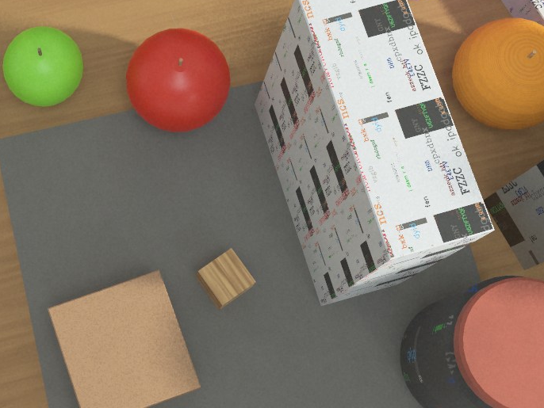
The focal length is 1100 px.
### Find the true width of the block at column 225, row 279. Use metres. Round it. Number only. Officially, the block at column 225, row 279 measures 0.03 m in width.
0.03

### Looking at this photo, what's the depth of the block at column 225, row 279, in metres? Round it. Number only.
0.71

